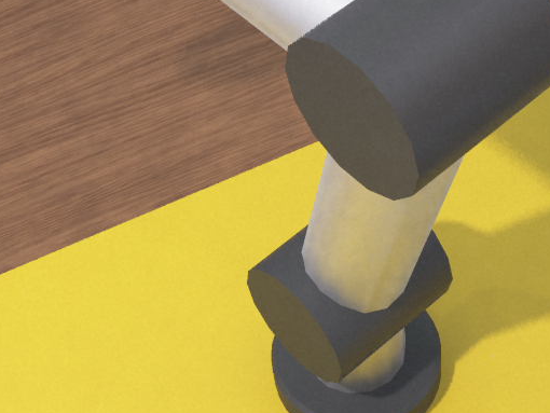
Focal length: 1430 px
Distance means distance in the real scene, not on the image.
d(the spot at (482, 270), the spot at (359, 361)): 9 in
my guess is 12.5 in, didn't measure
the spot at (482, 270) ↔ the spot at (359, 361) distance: 9 in
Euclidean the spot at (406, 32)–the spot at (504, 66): 2.3 in
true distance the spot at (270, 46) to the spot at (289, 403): 51.3 in
